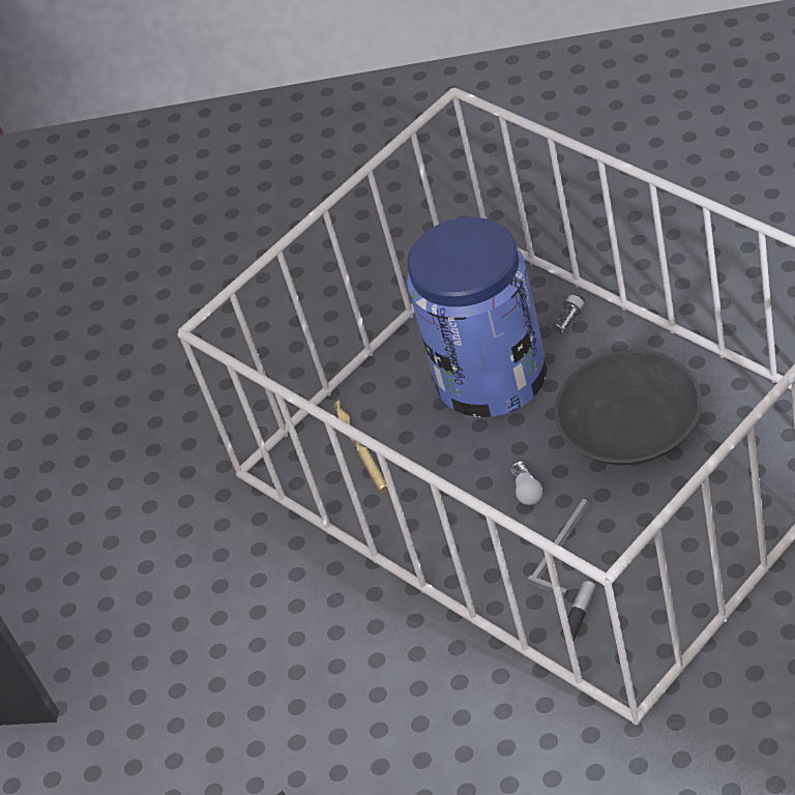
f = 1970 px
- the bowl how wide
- 0.11m
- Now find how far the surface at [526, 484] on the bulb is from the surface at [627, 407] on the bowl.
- 0.11m
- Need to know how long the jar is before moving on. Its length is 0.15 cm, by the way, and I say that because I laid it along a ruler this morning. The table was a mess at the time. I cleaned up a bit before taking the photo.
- 0.15 cm can't be right. It looks like about 0.15m.
